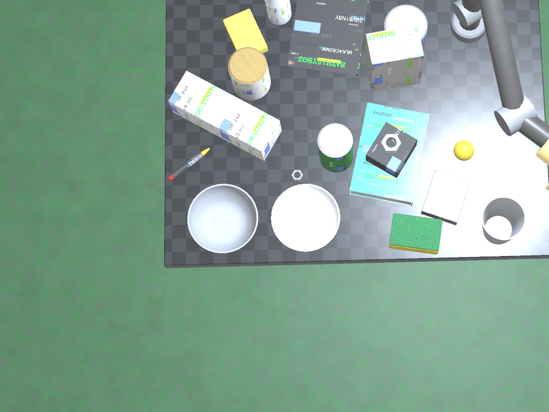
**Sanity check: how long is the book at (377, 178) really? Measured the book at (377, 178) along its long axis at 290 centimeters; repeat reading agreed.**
About 18 centimeters, going by the photo. Is 290 centimeters a typo?

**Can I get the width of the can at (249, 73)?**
~7 centimeters

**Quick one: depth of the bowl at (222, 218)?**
~256 centimeters

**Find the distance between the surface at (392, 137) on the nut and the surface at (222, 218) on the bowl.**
~36 centimeters

